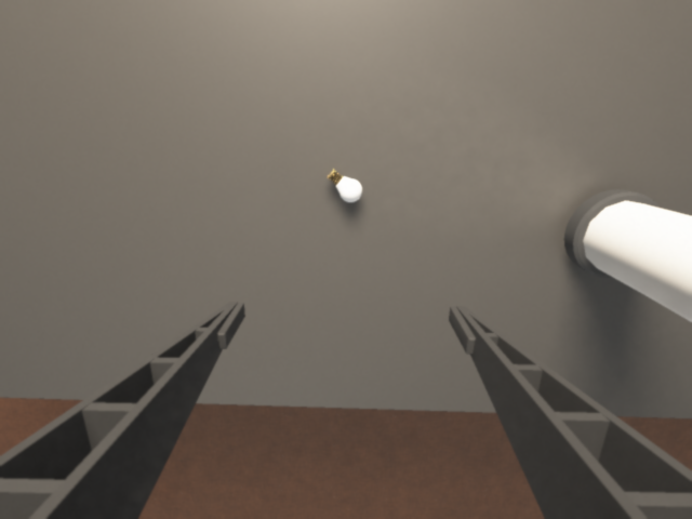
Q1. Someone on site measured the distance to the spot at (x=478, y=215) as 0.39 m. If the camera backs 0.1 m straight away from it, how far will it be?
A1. Going by the figure you gave, it's 0.49 m.

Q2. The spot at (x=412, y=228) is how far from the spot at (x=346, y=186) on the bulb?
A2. It comes to 0.086 m.

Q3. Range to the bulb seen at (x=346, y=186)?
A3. 0.36 m from the camera.

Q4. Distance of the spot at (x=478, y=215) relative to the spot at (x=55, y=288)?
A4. It comes to 0.465 m.

